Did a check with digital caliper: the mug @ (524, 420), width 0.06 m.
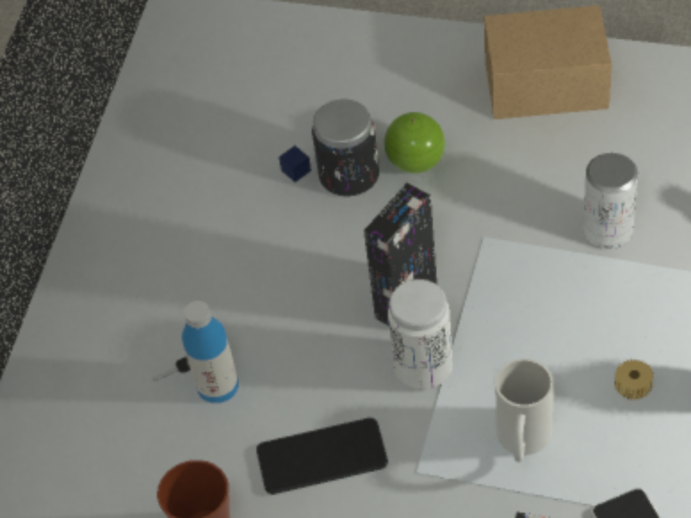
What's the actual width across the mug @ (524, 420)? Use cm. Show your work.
Real size = 6.0 cm (from the question)
Answer: 6.0 cm
